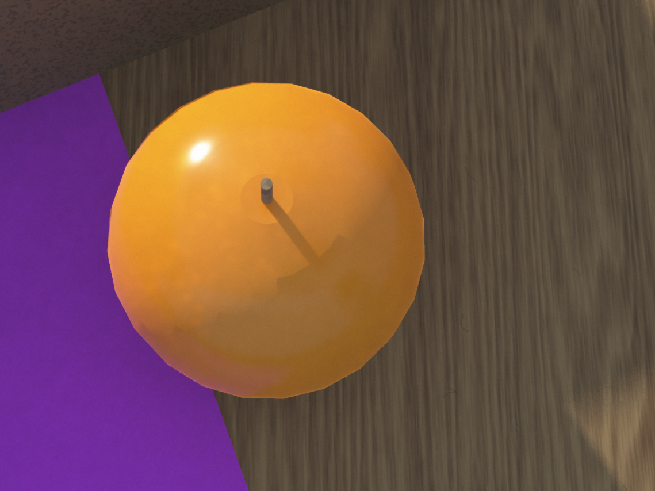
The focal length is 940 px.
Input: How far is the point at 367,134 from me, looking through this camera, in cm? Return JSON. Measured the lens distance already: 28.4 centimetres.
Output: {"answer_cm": 28.4}
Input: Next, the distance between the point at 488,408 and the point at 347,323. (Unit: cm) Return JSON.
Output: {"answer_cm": 10}
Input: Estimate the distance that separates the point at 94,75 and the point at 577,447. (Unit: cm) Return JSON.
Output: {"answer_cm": 23.2}
